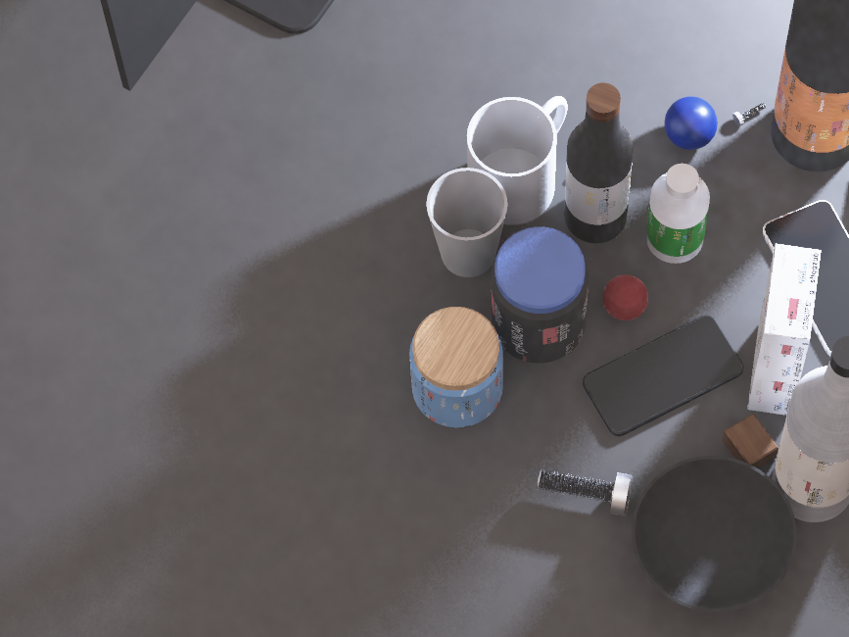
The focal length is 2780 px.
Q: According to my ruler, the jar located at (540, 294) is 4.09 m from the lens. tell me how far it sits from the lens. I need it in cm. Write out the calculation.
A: Depth ≈ 409.0 cm, as given
So the depth is 409.0 cm.
